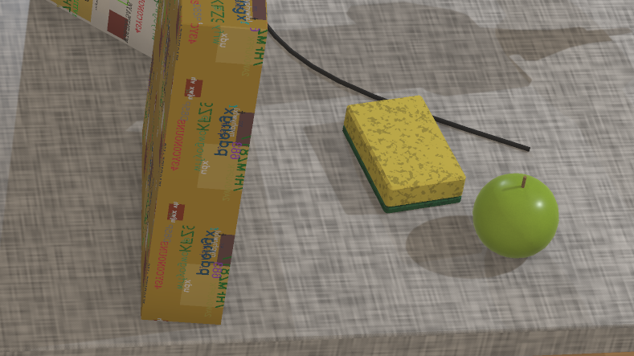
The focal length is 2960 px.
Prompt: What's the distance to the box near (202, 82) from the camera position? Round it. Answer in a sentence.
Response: Its depth is about 198 centimeters.

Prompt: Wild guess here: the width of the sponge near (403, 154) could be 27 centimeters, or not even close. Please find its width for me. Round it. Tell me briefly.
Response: Around 7 centimeters, I'd say.

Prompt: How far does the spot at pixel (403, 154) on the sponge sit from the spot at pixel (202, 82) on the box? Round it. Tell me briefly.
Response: Around 32 centimeters.

